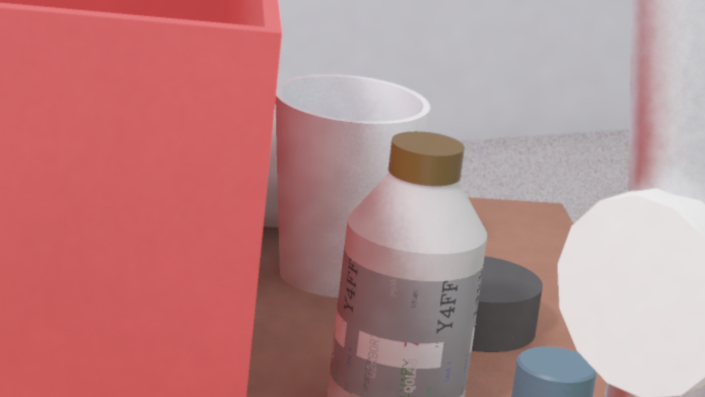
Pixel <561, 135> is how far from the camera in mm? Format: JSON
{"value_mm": 4060}
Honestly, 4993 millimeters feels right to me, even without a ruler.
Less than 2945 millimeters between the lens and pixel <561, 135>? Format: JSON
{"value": false}
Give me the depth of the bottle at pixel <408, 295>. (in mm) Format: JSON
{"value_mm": 840}
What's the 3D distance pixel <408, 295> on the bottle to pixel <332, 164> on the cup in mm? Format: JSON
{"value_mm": 142}
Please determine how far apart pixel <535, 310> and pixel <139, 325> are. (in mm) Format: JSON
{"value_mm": 358}
